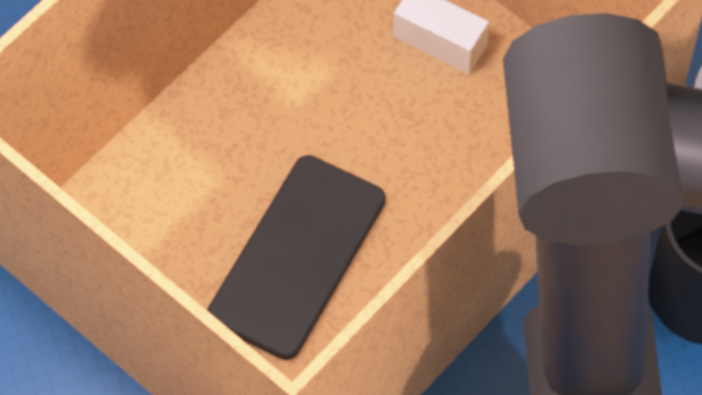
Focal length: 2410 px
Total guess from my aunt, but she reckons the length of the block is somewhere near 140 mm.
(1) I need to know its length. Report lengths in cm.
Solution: 7
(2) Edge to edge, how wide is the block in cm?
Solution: 4
